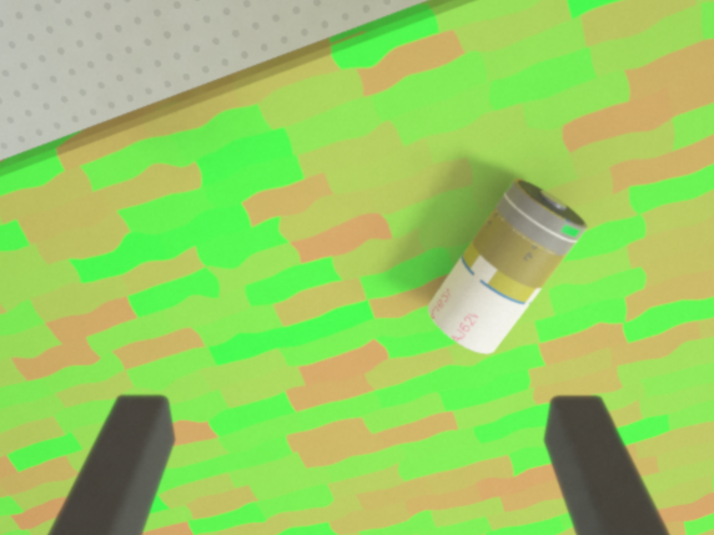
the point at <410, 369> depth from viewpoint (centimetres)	25
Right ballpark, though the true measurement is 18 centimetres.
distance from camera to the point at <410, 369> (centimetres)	18
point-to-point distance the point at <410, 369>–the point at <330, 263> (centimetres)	4
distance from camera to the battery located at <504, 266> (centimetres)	15
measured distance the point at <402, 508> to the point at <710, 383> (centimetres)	9
